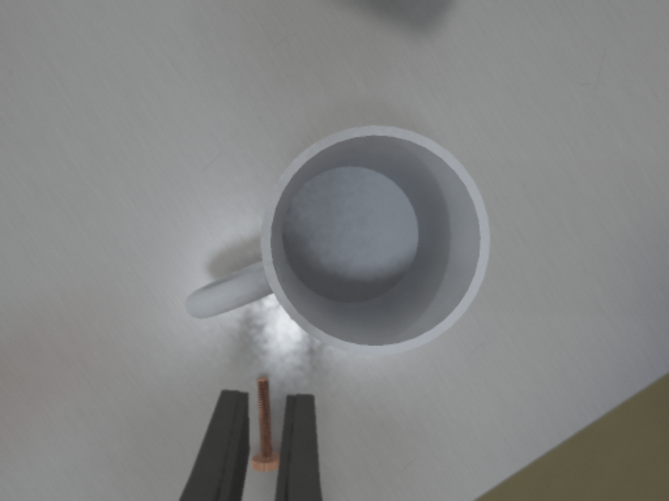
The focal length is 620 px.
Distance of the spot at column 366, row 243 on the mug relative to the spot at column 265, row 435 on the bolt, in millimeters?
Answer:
104 millimetres
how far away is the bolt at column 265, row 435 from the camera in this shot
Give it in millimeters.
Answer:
296 millimetres
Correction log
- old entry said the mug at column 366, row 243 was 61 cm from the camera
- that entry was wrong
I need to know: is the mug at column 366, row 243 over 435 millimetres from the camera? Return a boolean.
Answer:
false
